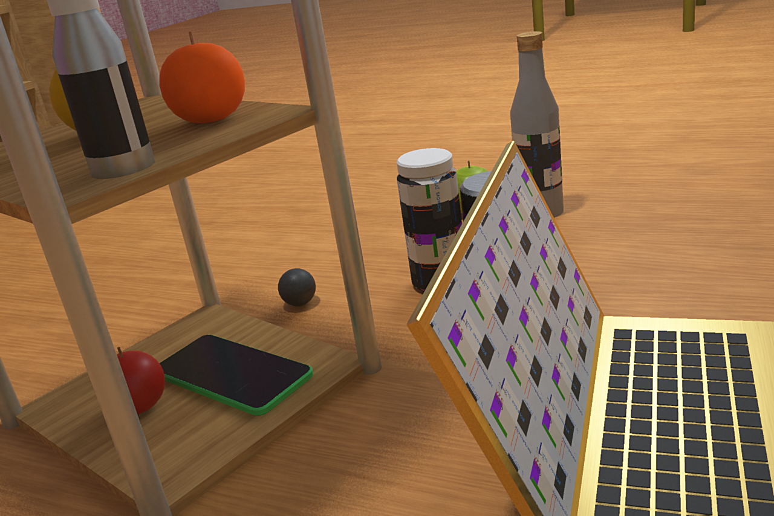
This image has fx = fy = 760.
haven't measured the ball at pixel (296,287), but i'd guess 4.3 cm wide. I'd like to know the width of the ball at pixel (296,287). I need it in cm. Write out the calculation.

Distance from the camera: about 84.8 cm
Opposite edges: (283, 300), (310, 273)
Size in pixels = sqrt((310 - 283)^2 + (300 - 273)^2) = 38 px
Actual size = distance from the camera * size in pixels / focal length = 84.8 * 38 / 760 = 4.2 cm
